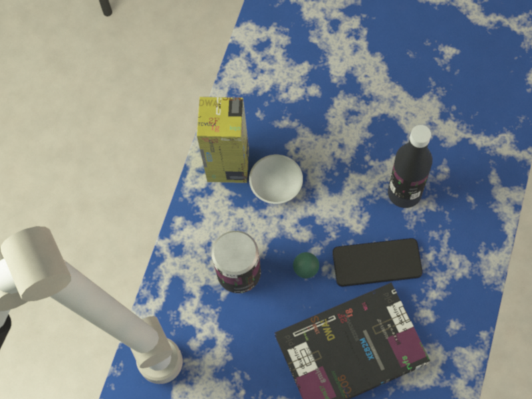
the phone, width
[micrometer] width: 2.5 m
I think there's been a mix-up: it looks like 0.07 m, not 2.5 m.

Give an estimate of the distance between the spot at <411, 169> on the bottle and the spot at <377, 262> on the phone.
0.19 m

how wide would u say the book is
0.15 m

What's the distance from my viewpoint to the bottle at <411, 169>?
1.5 m

